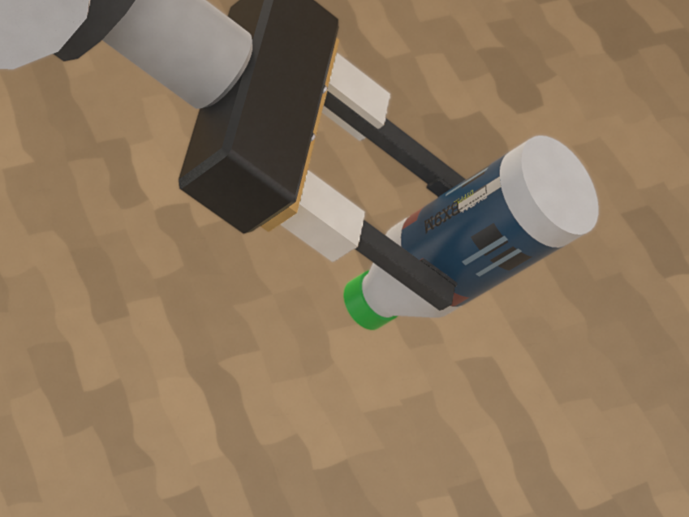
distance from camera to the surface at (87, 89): 301 cm
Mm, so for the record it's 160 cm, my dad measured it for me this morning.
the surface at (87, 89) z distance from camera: 160 cm
